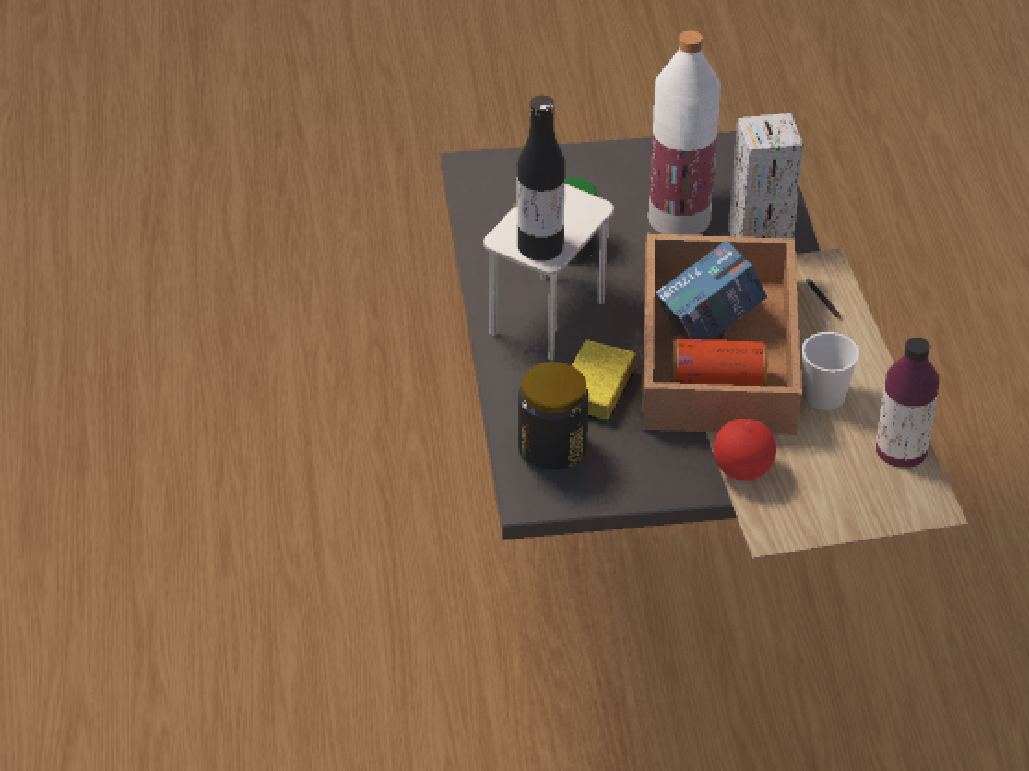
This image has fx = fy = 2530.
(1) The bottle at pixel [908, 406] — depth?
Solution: 315 centimeters.
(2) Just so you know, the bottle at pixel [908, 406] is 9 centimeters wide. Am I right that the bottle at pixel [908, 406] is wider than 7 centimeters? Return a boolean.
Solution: True
